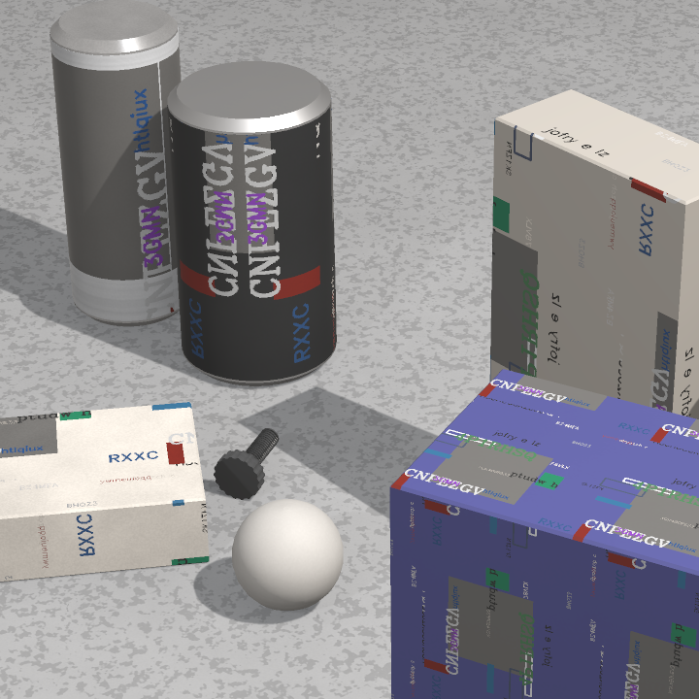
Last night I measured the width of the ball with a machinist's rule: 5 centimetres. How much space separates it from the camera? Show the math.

Real span = 5.0 cm (from the question)
Endpoints: (232, 554), (342, 554)
Span in the image = 342 - 232 = 110 px
Focal length ~ 2290 px
Depth = focal length * real span / span in the image = 2290 * 5.0 / 110 = 104.1 cm
